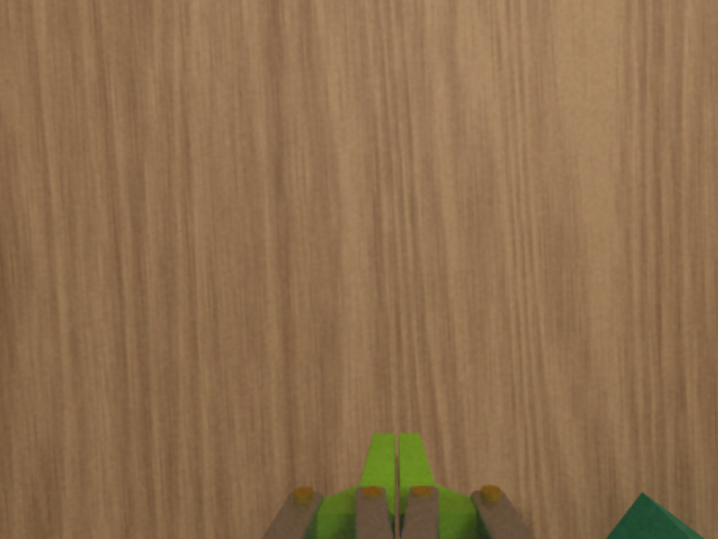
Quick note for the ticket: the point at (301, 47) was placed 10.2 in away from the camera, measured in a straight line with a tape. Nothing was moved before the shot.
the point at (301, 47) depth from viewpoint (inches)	10.2
